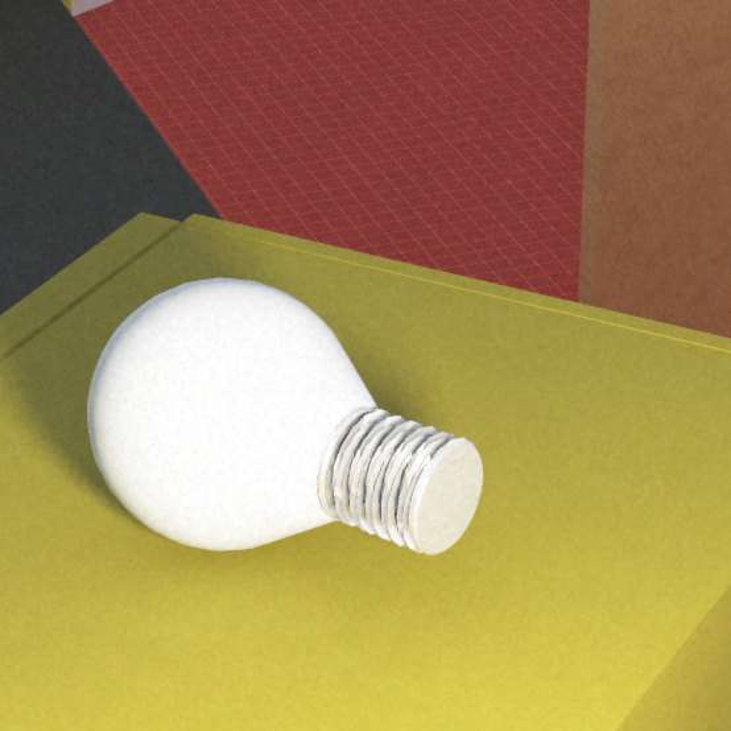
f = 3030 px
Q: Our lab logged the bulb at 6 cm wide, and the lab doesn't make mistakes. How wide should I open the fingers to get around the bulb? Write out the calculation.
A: Actual span = 6.0 cm (from the question)
Answer: 6.0 cm
